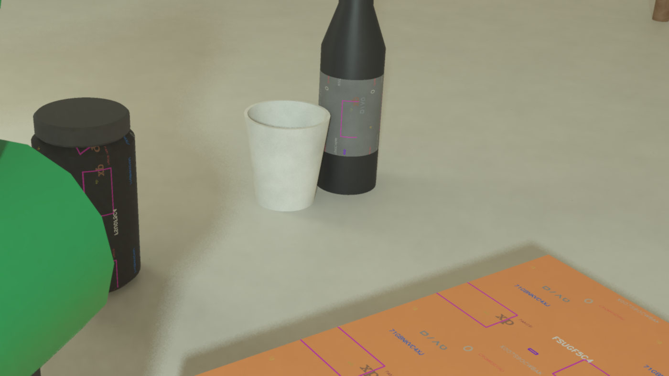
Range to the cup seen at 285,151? Roughly 80.5 centimetres from the viewpoint.
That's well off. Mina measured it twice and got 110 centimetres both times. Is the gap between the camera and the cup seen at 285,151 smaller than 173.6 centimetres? Yes.
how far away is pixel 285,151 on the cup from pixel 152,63 I get 66.2 centimetres.
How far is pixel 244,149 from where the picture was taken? It's 132.4 centimetres away.
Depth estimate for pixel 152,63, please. 167.4 centimetres from the camera.
